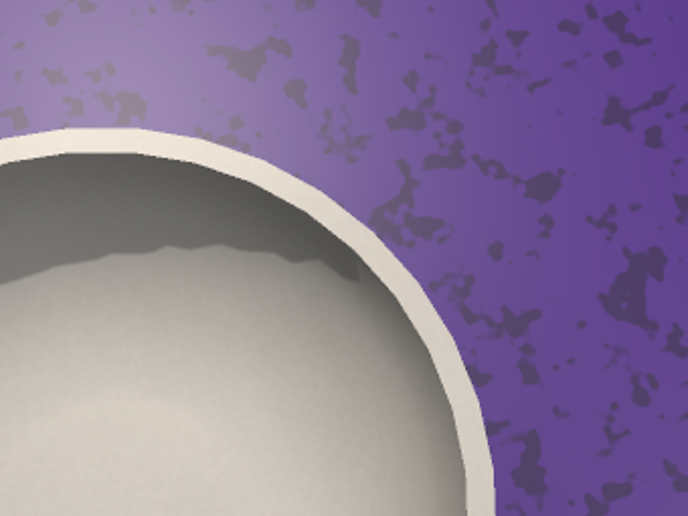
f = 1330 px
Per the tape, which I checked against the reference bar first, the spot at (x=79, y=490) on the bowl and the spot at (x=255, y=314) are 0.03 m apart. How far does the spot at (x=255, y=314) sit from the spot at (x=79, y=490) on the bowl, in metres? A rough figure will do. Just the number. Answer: 0.03
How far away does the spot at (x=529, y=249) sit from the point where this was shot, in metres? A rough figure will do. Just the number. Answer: 0.17
